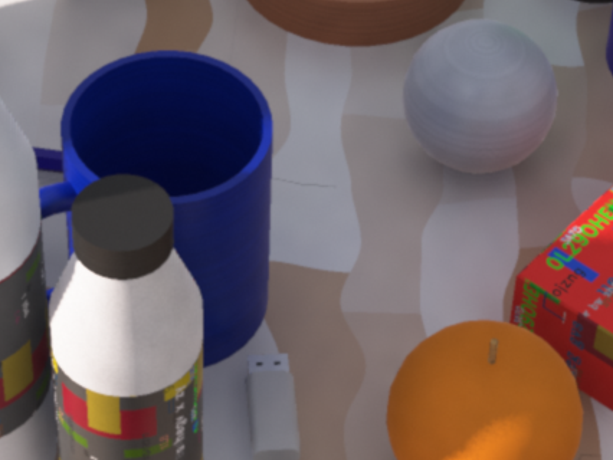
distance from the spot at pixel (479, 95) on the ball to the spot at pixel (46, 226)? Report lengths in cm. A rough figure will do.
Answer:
My estimate is 16 centimetres.
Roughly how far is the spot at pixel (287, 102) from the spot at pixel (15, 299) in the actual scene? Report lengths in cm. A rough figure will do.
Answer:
Just about 23 centimetres.
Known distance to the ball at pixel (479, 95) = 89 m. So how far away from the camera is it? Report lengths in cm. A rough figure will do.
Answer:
Roughly 89 centimetres. The 89 m figure must have the wrong number or unit.
